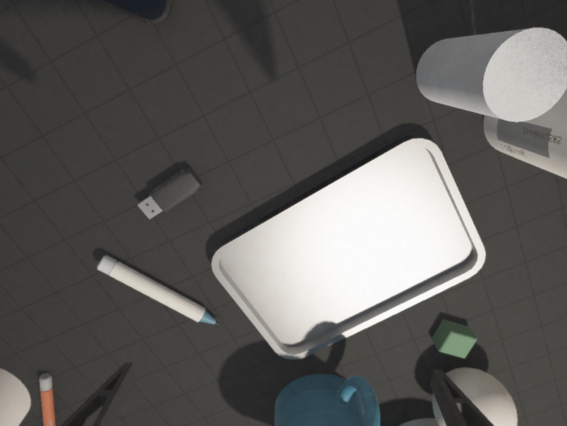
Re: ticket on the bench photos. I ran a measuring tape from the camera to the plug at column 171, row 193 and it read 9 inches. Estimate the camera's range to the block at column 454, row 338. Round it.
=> 11 inches
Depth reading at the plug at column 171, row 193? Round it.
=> 9 inches
